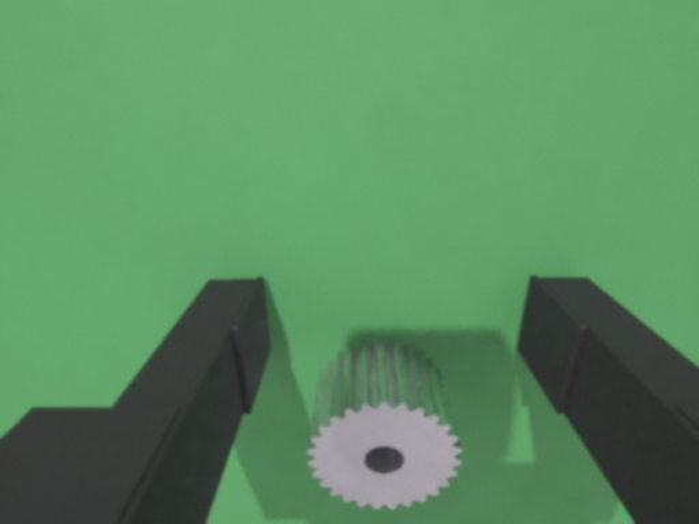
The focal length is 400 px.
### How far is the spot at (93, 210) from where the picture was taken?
9.4 cm.

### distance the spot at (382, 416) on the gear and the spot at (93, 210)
8.3 cm.

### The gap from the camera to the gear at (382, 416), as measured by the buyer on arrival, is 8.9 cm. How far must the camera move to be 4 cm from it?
4.9 cm.

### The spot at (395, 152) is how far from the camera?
8.7 cm.

